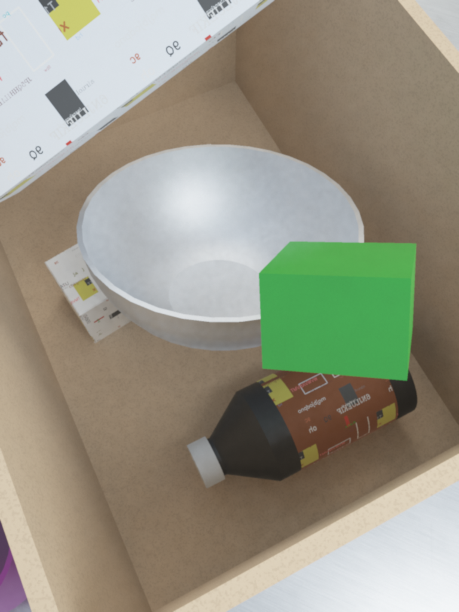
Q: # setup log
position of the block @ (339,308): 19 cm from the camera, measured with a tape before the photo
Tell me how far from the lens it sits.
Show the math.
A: Depth: about 19.0 cm (your figure)
No estimate is needed, so the answer is 19.0 cm.
